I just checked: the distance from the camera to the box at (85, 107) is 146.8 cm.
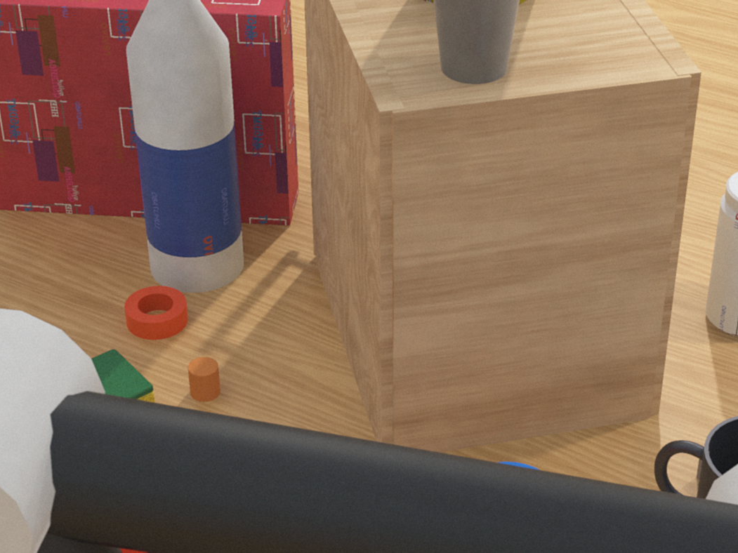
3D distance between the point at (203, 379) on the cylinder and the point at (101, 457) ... 68 cm
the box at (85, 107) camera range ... 146.8 cm
